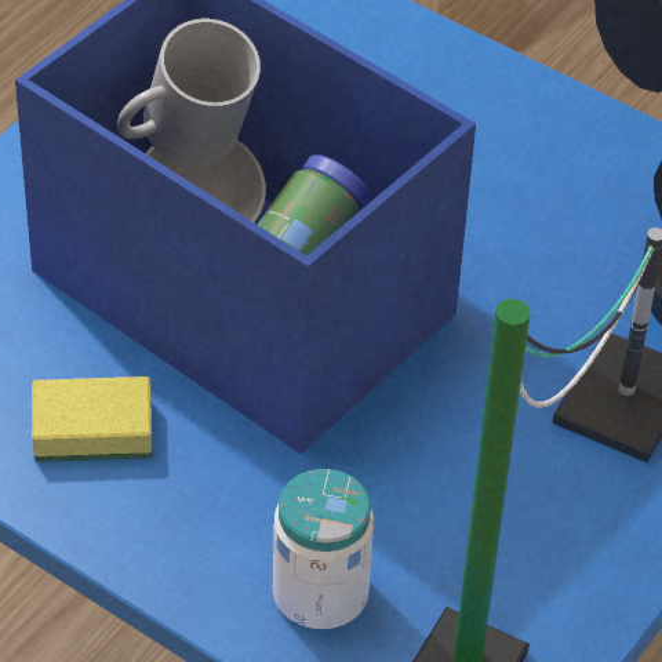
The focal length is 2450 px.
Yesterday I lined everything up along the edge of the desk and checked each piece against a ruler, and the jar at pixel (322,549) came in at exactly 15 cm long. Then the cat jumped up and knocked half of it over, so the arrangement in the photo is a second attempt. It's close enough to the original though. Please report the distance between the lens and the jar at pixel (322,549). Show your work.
True size ≈ 15.0 cm (given)
Opposite edges: (323, 469), (323, 628)
Apparent size = 628 − 469 = 159 px
Distance = focal length × true size / apparent size = 2450 × 15.0 / 159 = 231.1 cm
